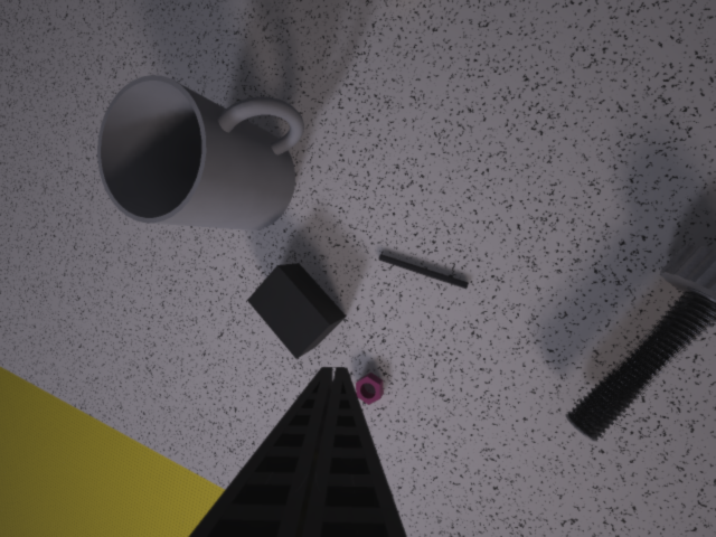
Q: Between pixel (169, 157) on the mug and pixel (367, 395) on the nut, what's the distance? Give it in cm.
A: 23.9 cm
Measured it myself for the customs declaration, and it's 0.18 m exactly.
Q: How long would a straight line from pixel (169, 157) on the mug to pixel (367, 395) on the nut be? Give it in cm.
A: 18 cm
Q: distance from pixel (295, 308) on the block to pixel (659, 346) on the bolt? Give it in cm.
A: 16.6 cm
